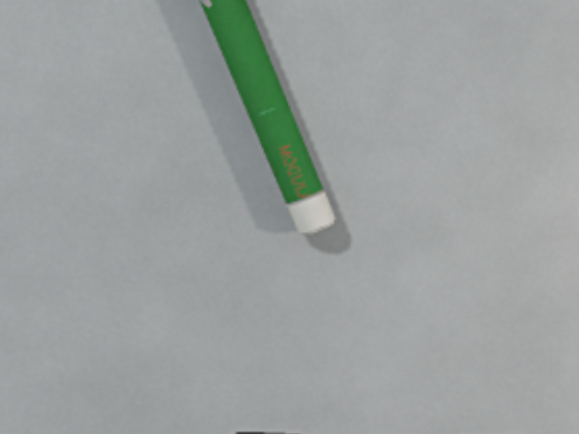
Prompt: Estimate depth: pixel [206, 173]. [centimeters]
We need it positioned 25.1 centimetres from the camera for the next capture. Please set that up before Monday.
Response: Roughly 20.1 cm

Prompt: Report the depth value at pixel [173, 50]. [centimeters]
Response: Roughly 19.8 cm

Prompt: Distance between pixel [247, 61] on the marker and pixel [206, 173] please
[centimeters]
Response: Roughly 3.5 cm

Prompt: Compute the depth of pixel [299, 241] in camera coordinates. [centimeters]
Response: Roughly 20.5 cm

